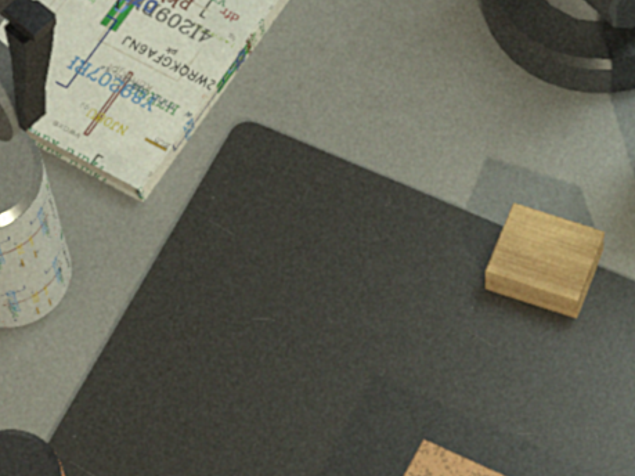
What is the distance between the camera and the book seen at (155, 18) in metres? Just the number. 1.76
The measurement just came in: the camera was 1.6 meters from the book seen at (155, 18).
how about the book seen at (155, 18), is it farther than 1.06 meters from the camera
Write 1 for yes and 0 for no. 1
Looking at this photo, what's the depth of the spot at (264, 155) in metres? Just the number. 1.57
